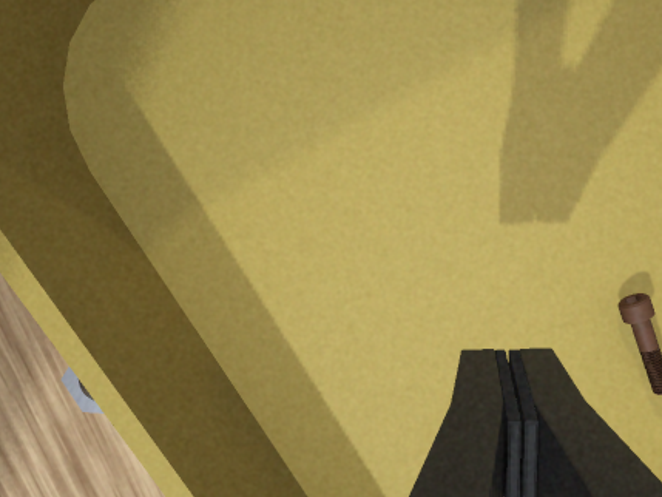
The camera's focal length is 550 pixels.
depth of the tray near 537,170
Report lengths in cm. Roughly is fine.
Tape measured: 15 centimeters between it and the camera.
The depth is 15 centimeters.
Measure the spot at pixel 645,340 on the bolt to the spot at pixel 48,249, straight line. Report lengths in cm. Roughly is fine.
Straight line: 16 centimeters.
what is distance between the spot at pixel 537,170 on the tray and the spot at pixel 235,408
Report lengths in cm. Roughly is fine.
11 centimeters
